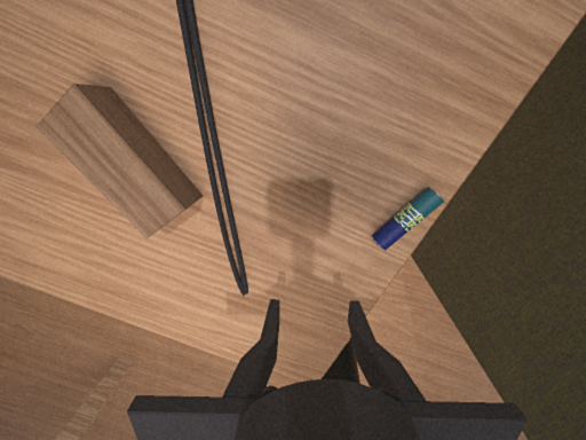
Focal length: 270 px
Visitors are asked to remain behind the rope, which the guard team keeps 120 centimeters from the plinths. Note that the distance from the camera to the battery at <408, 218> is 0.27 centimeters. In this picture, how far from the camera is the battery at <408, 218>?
It looks closer to 17.6 centimeters, so I'd double-check that 0.27 centimeters.

